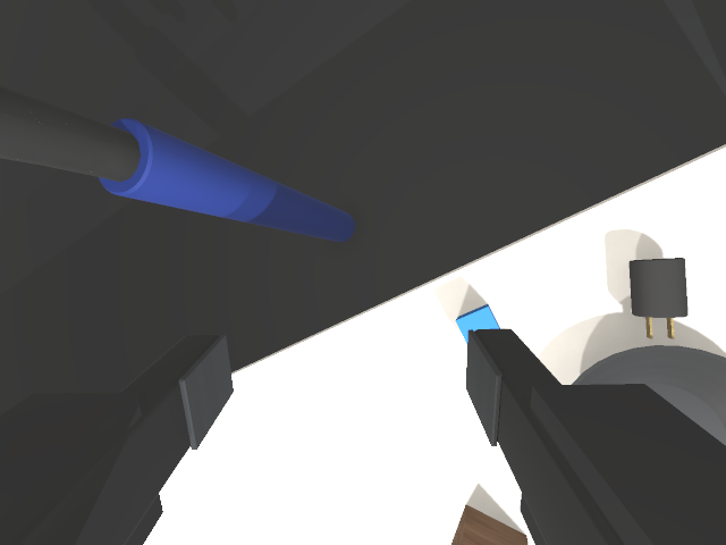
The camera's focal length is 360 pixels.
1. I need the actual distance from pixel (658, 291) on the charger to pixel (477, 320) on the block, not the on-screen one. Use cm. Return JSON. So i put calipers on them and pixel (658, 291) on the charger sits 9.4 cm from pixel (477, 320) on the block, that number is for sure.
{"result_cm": 9.4}
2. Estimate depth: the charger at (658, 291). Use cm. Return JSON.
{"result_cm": 19.3}
